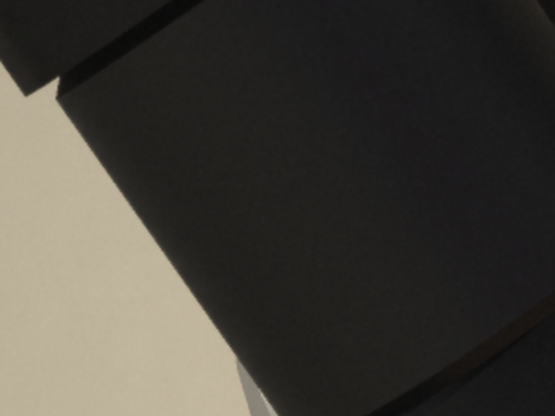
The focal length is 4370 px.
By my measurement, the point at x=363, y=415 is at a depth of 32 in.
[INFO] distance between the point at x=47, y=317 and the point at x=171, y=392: 5.5 in
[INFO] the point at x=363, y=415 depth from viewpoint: 32 in
